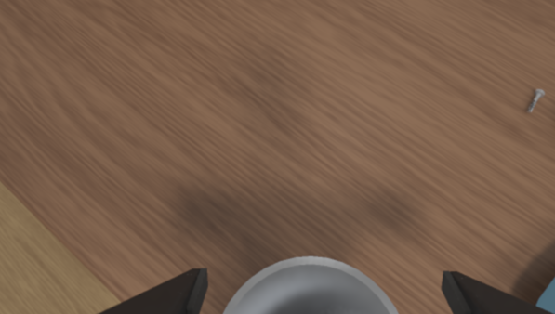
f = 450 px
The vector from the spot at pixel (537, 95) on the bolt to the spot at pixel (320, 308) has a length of 236 mm.
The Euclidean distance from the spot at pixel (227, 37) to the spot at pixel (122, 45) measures 86 mm.
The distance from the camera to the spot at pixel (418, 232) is 298 mm.
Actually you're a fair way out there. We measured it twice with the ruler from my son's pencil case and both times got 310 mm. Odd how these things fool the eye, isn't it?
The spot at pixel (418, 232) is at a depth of 310 mm.
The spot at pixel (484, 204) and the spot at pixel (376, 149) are 86 mm apart.
